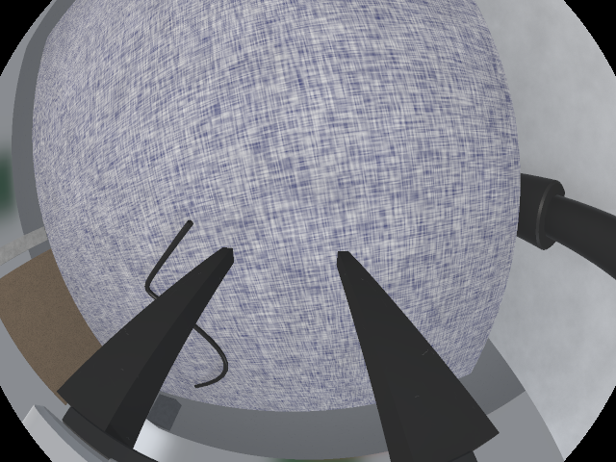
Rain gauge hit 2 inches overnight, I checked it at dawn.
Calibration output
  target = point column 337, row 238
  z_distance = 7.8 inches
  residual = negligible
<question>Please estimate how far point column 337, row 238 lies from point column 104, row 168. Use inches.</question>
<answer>12.1</answer>
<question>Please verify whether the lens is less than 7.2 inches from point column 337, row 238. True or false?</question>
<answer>false</answer>
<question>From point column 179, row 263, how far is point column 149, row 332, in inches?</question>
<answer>7.3</answer>
